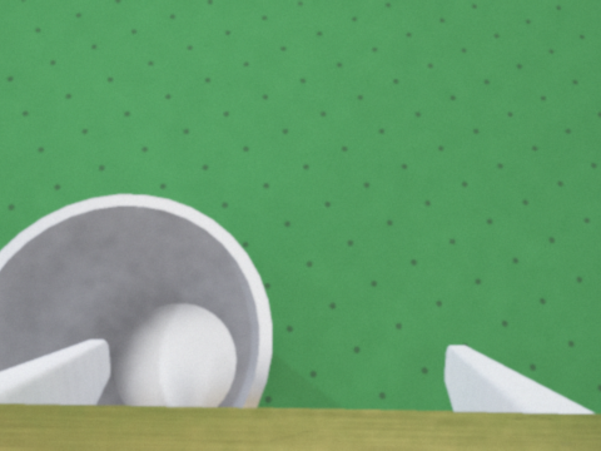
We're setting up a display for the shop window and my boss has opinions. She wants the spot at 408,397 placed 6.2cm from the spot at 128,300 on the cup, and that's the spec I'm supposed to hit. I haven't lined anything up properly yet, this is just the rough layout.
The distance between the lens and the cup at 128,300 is 19.5cm.
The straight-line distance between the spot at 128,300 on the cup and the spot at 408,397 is 11.6cm.
